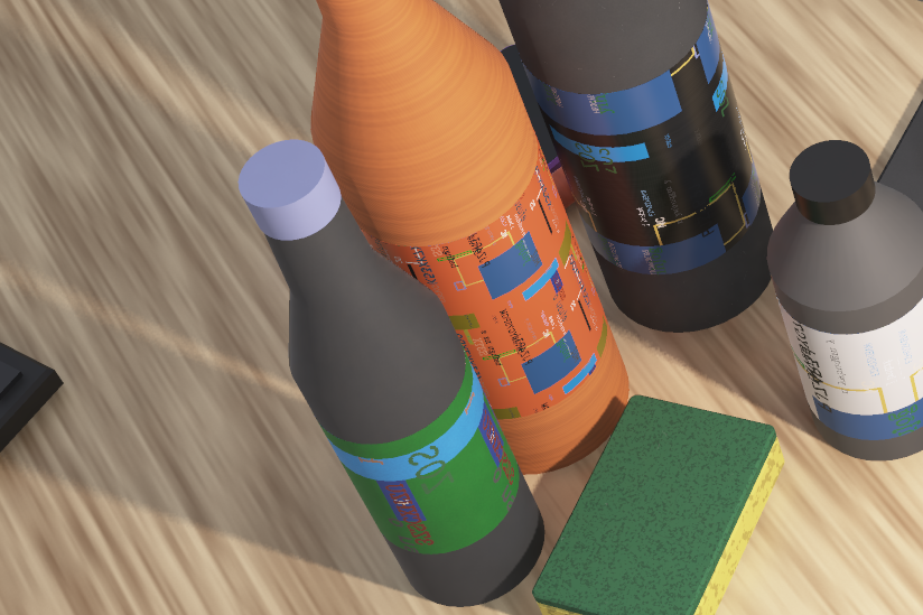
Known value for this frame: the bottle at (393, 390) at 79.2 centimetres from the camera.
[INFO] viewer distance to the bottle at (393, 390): 79.2 centimetres.
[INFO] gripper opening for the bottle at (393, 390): 5.3 centimetres.
